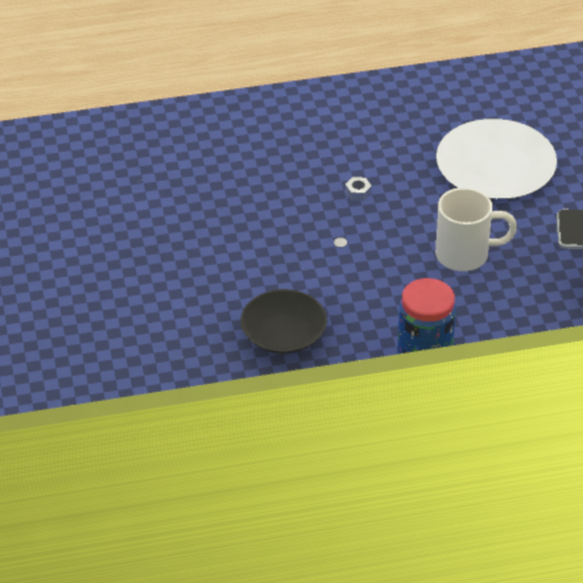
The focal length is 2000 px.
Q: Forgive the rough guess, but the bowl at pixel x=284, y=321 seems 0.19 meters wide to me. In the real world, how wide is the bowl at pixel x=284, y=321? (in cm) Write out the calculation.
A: Distance from the camera ≈ 270.1 cm
Endpoints: (240, 321), (326, 321)
Span in pixels = 326 - 240 = 86 px
Real span = distance from the camera · span in pixels / focal length = 270.1 · 86 / 2000 = 11.6 cm
